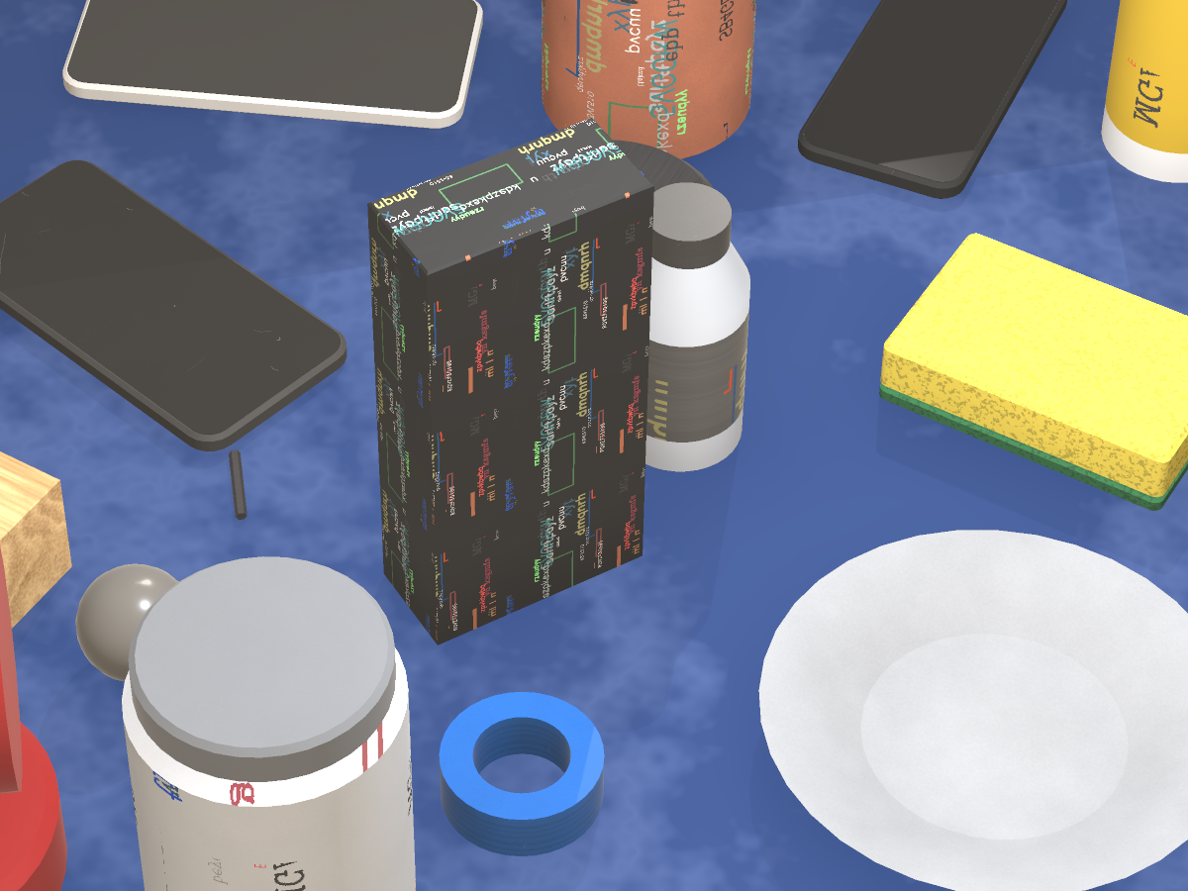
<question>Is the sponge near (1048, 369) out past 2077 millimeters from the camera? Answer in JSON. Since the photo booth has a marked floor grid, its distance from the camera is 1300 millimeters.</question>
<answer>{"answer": false}</answer>
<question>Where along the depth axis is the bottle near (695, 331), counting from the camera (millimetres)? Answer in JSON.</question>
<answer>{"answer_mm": 1251}</answer>
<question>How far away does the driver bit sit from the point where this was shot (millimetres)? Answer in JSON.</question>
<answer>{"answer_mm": 1289}</answer>
